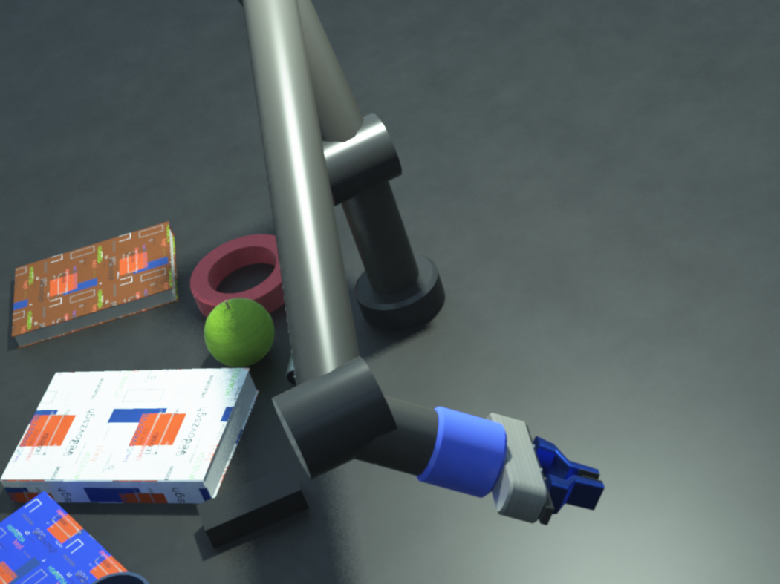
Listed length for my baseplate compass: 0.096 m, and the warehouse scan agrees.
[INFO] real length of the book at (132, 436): 0.22 m
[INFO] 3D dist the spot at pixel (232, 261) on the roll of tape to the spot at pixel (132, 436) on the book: 0.28 m
